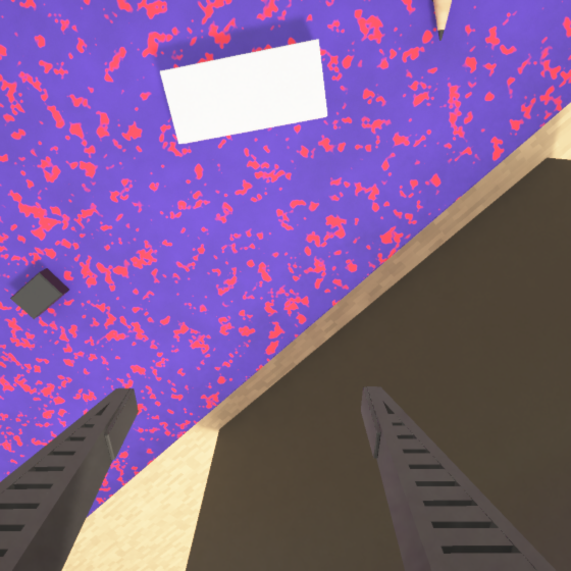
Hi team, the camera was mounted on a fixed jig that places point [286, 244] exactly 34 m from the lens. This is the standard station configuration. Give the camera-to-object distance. That 34 m doesn't fit this picture. I'd estimate 34.4 centimetres.
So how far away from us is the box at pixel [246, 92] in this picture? I'd say 27.5 centimetres.
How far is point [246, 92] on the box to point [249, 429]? The distance is about 95 centimetres.
